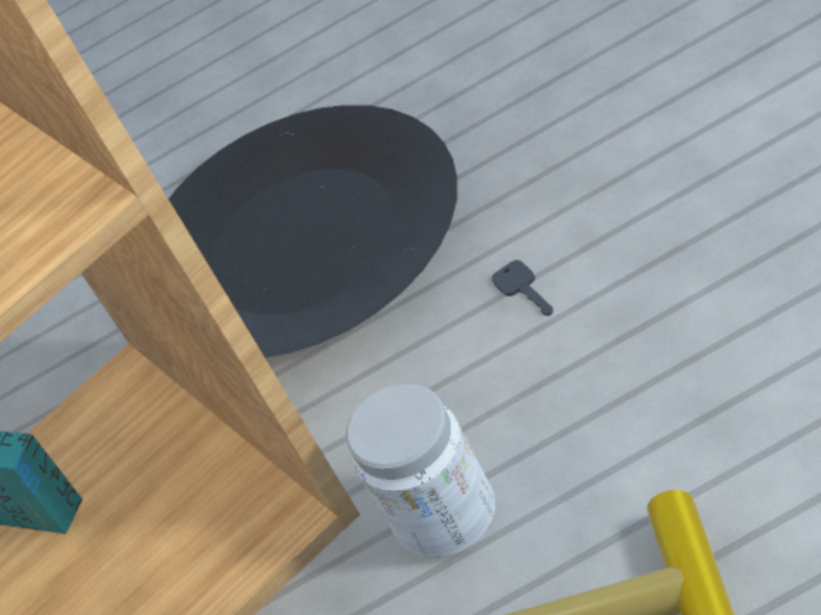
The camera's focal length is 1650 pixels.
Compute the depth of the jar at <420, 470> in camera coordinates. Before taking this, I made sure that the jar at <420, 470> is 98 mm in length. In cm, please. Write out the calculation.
Physical size ≈ 9.8 cm (given)
Opposite edges: (376, 391), (463, 548)
Apparent size = √((463 - 376)² + (548 - 391)²) = 179 px
Distance = focal length · physical size / apparent size = 1650 · 9.8 / 179 = 90.3 cm
